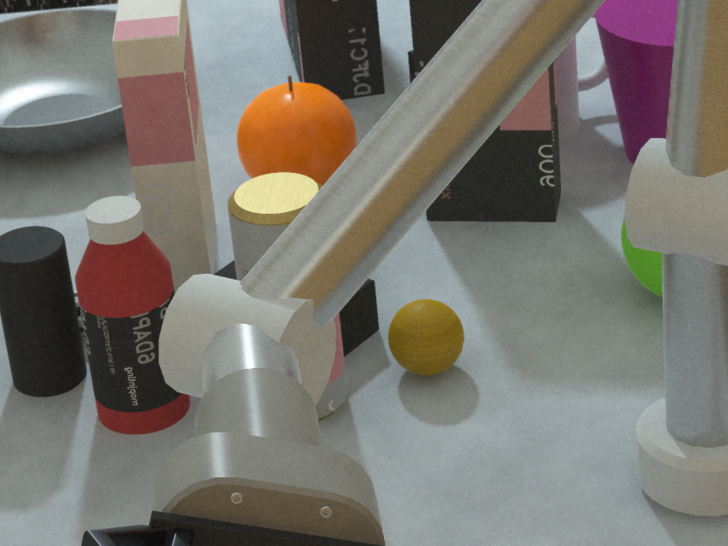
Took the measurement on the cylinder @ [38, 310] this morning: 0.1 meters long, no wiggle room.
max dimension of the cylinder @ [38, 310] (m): 0.1
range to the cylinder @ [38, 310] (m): 1.3
